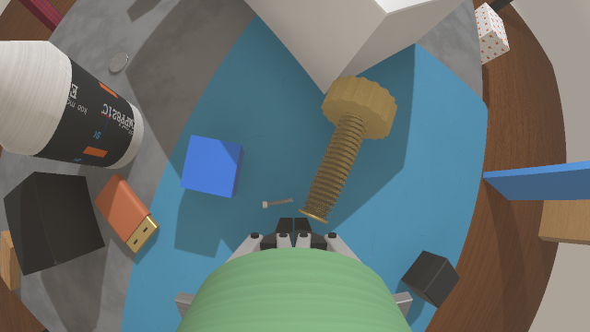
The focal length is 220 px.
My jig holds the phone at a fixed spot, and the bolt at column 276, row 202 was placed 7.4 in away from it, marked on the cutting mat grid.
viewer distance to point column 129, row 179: 6.7 in
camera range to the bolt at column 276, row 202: 7.4 in
